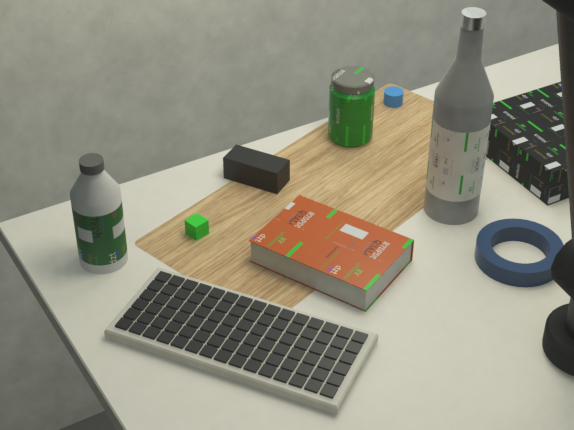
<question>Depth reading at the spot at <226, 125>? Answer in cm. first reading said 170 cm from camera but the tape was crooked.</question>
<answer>201</answer>
